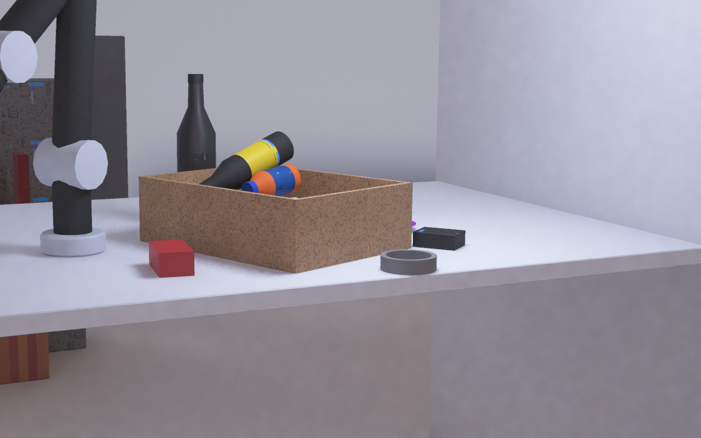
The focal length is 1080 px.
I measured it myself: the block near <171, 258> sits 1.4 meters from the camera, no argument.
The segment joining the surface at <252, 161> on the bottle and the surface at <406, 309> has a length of 2.07 meters.
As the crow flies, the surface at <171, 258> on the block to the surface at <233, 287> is 0.1 meters.
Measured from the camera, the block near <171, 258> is 1.4 meters away.
